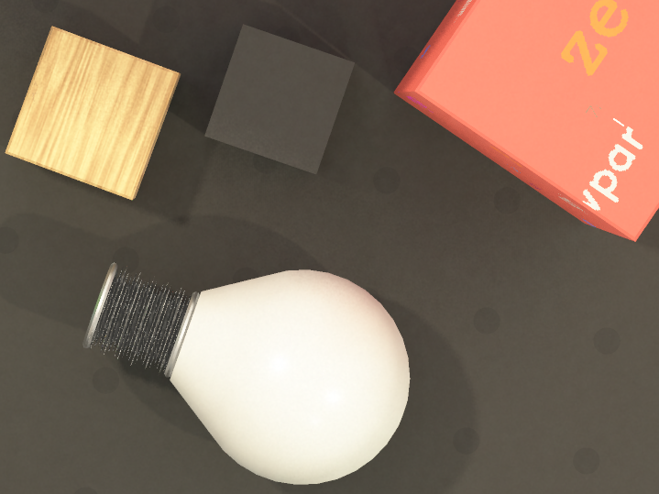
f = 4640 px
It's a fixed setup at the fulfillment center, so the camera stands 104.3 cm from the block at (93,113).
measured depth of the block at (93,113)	104.3 cm
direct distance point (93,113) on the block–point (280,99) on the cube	4.2 cm
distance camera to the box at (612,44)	93 cm
